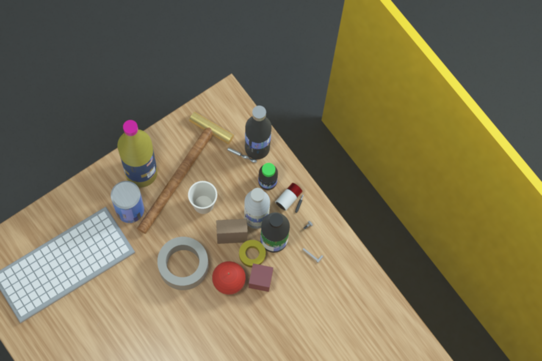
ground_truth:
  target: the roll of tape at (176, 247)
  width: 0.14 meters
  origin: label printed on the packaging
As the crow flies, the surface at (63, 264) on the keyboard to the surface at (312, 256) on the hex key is 0.7 meters.
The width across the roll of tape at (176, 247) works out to 0.14 meters.
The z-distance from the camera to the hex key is 3.3 meters.
